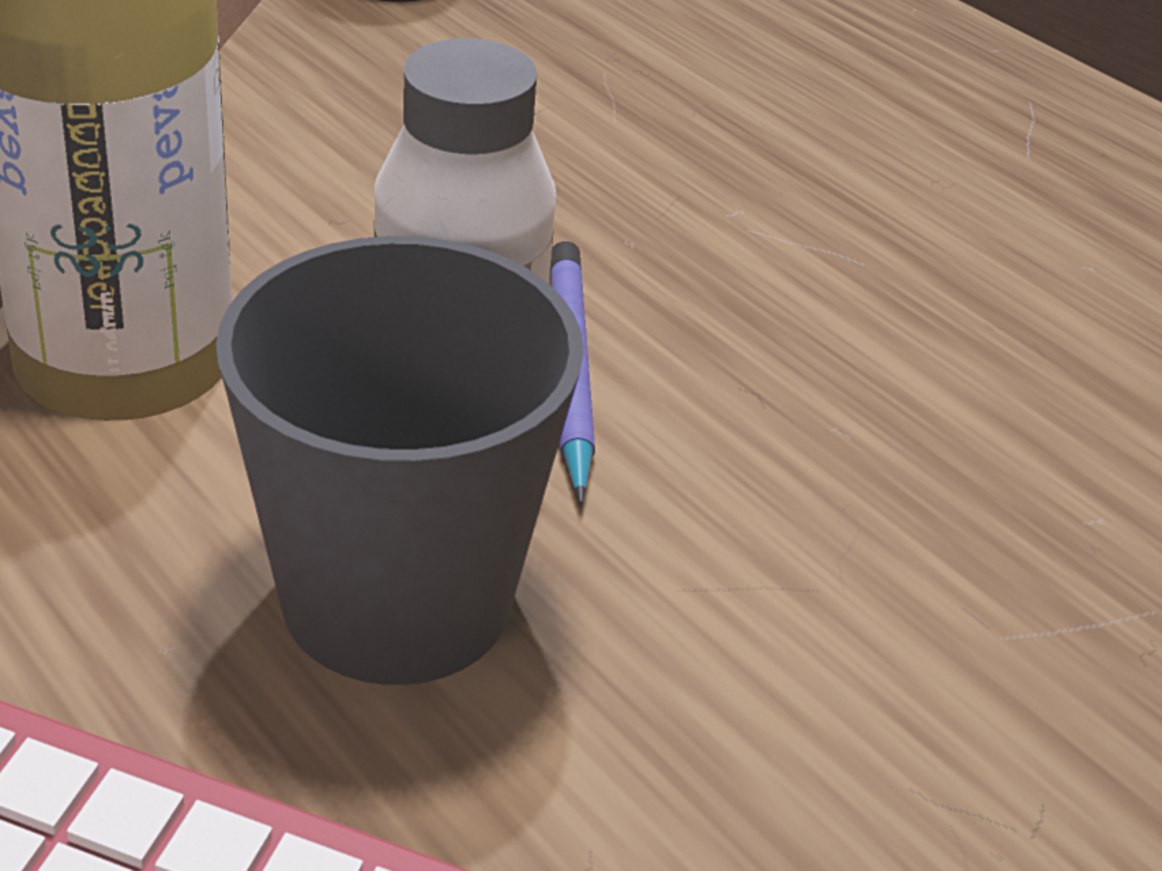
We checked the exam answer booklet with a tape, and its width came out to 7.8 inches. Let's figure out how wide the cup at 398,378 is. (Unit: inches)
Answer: 2.6 inches
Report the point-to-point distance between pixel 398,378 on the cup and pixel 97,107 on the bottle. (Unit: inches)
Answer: 3.6 inches
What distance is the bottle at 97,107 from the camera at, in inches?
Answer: 16 inches
